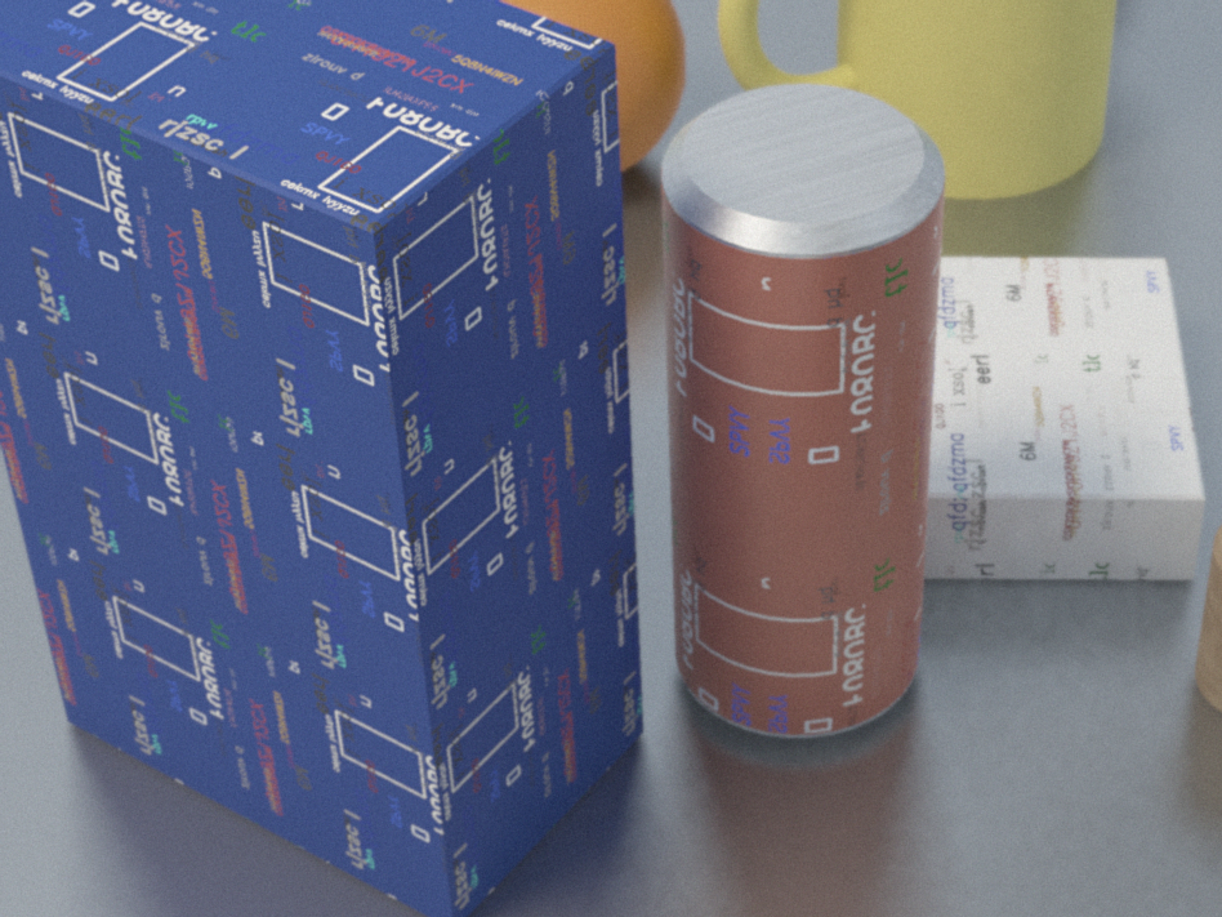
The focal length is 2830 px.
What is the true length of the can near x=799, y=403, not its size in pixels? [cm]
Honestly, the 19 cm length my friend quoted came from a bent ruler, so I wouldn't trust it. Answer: 13.8 cm
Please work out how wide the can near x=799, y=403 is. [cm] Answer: 5.2 cm
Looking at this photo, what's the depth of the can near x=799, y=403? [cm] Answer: 53.3 cm
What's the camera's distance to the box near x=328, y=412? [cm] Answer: 48 cm
